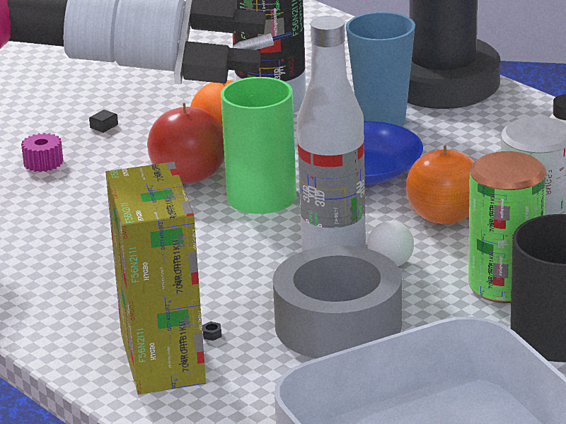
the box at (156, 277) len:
19 cm.
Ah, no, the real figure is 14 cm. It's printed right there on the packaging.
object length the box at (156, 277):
14 cm.
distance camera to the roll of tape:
126 cm.
